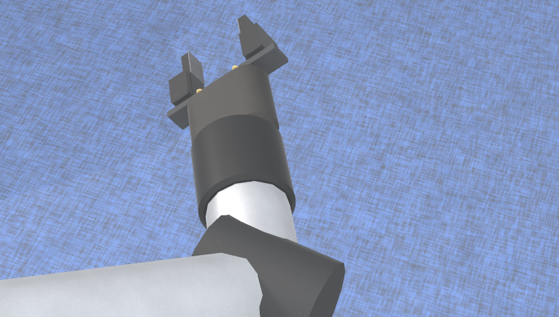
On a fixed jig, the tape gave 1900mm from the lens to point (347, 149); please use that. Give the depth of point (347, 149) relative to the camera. 1900mm.
